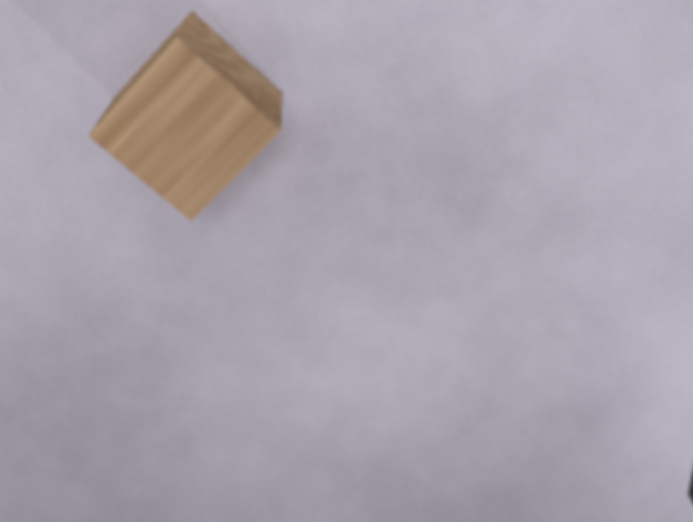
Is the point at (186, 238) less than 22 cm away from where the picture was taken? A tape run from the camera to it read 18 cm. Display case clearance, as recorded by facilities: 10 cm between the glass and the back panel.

Yes

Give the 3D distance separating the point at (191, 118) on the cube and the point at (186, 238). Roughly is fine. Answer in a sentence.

I get 4 cm.

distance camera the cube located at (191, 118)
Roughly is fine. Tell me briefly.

15 cm from the camera.

